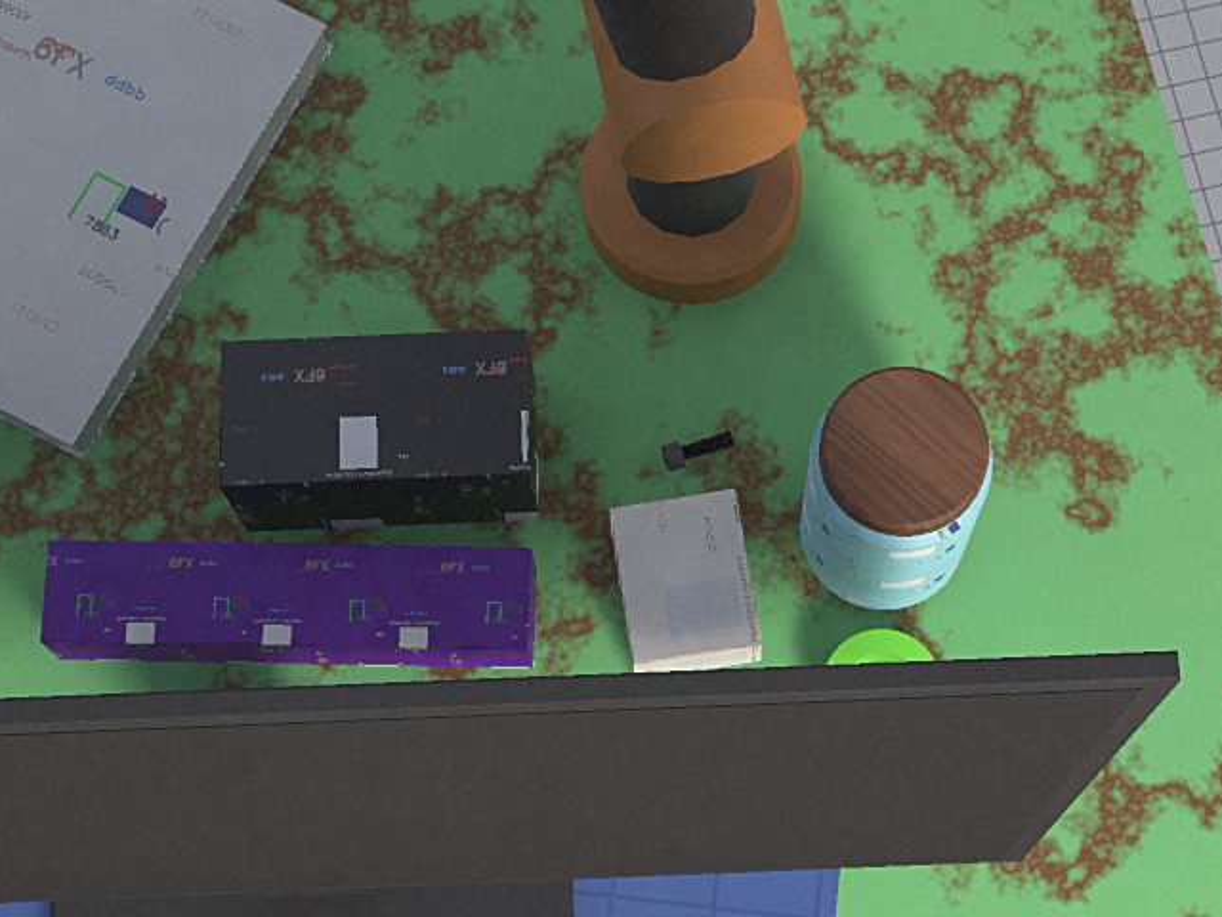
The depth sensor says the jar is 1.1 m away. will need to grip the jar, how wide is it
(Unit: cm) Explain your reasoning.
Distance from the camera = 110.0 cm (given)
Opposite edges: (810, 464), (979, 512)
Size in the image = √((979 - 810)² + (512 - 464)²) = 176 px
Focal length ≈ 2680 px
Real size = distance from the camera · size in the image / focal length = 110.0 · 176 / 2680 = 7.2 cm
